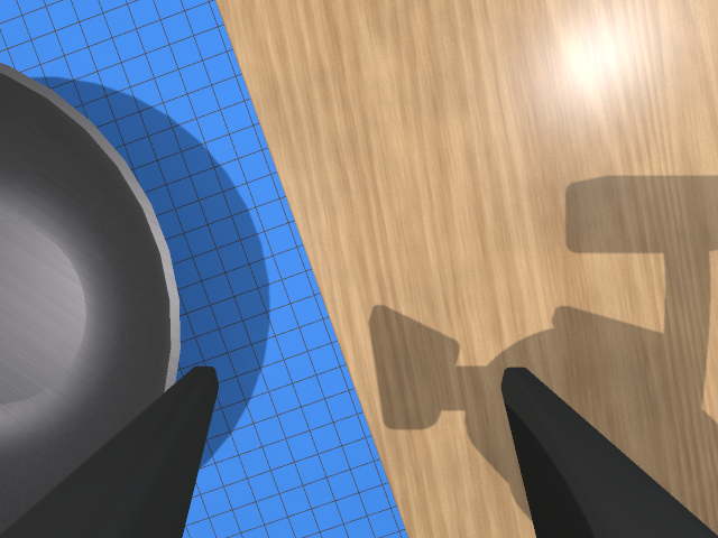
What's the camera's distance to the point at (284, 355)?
192 mm
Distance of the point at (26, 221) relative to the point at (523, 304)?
198 mm
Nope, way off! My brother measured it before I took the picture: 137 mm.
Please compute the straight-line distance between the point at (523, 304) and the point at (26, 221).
137 mm
